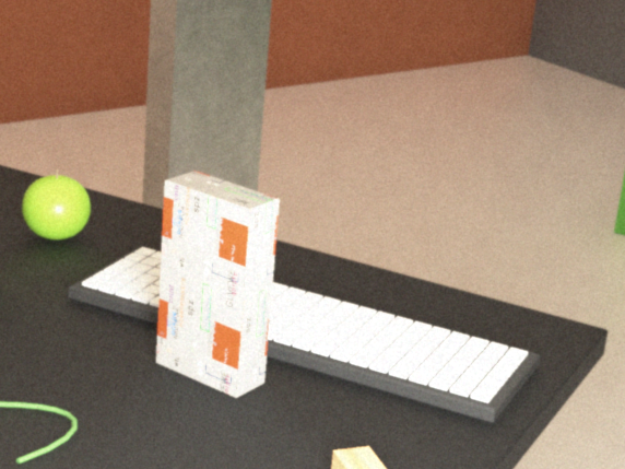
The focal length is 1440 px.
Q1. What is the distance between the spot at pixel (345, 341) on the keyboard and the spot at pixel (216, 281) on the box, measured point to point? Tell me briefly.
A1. 0.16m or so.

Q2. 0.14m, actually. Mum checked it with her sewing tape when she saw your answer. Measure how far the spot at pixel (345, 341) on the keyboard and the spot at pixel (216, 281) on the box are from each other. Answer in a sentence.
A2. I get 0.14m.

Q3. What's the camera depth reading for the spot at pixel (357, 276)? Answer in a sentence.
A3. It's 1.29m away.

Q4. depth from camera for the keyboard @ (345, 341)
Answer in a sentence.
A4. The depth is 1.12m.

